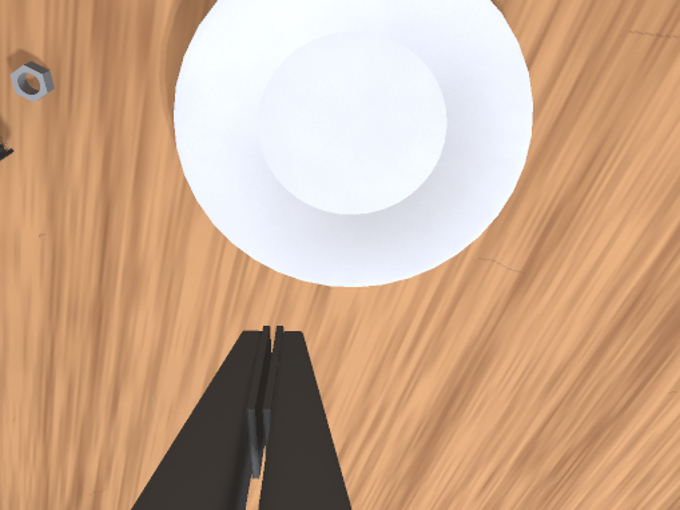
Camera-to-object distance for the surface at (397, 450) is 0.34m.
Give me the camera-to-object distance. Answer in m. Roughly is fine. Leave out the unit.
0.34
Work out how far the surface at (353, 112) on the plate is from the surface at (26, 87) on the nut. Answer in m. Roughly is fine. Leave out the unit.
0.13
